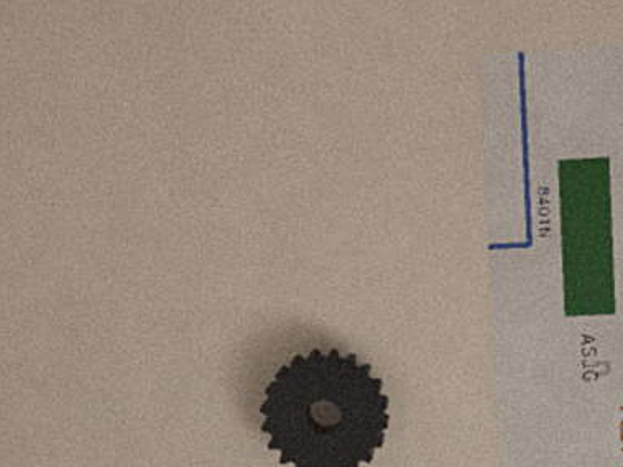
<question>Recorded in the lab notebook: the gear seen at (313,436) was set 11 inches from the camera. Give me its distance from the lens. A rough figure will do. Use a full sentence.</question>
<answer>The camera sees the gear seen at (313,436) at a depth of 11 inches.</answer>
